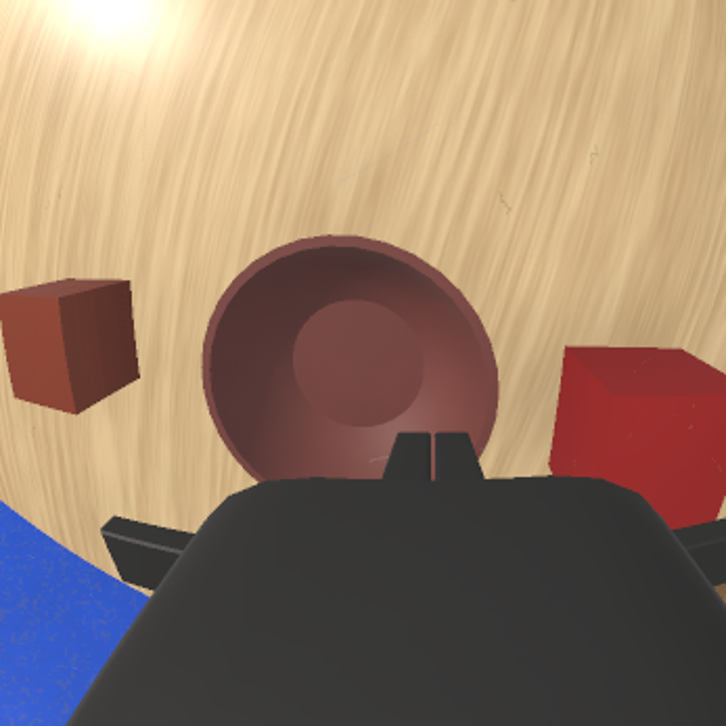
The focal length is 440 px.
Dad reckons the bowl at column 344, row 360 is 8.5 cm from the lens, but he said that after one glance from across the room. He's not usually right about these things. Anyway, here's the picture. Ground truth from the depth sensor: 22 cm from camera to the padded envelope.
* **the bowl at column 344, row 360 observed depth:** 14.9 cm
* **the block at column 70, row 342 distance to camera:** 13 cm
